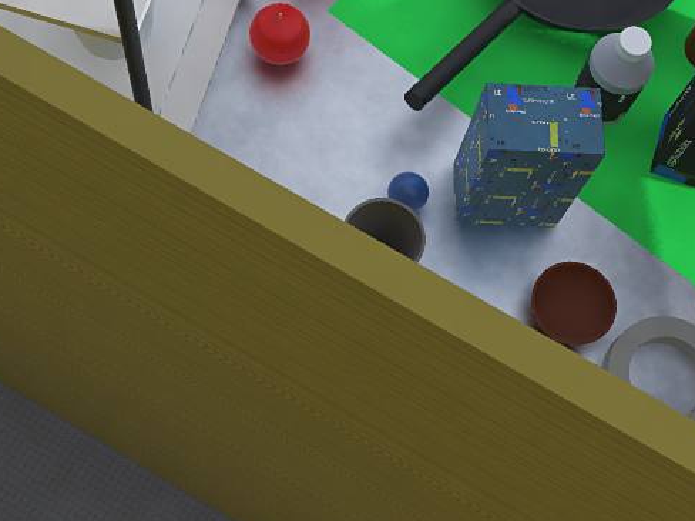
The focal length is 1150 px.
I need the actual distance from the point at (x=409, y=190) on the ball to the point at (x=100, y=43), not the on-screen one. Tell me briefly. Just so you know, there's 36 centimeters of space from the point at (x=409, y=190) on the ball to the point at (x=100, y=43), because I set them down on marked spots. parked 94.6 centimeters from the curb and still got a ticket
Based on your figure, 36 centimeters.
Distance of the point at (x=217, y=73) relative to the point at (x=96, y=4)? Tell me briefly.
I get 39.4 centimeters.
